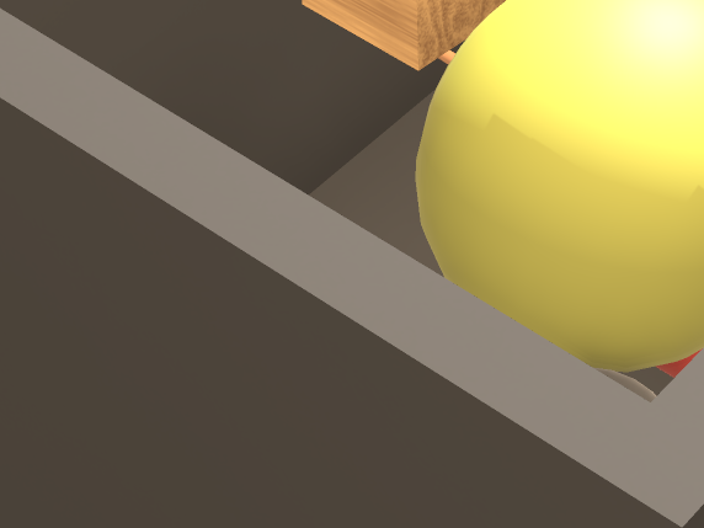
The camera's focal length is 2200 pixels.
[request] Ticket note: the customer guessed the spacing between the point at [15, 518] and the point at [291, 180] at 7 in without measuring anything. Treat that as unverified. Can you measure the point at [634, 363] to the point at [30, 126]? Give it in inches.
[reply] 7.1
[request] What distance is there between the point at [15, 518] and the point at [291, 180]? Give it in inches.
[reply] 9.2
